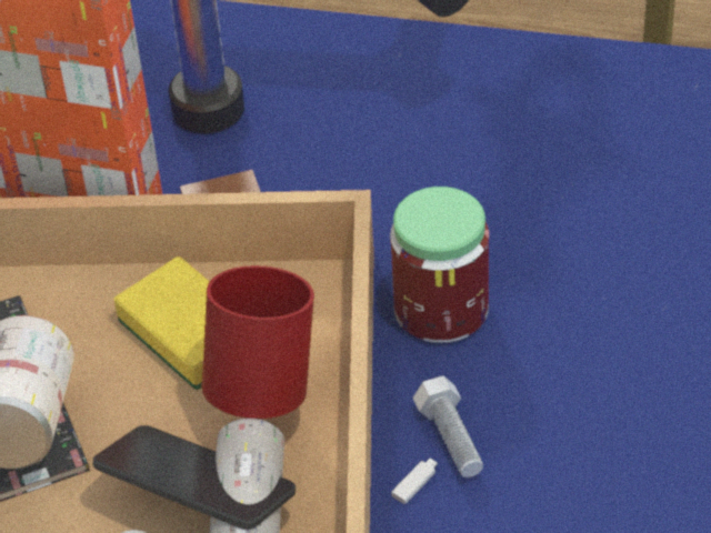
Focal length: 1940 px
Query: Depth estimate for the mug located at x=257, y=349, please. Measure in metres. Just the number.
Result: 1.49
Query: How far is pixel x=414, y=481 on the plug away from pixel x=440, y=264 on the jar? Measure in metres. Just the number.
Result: 0.18
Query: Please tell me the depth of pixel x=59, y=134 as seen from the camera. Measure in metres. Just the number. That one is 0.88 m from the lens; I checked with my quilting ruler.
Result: 0.88
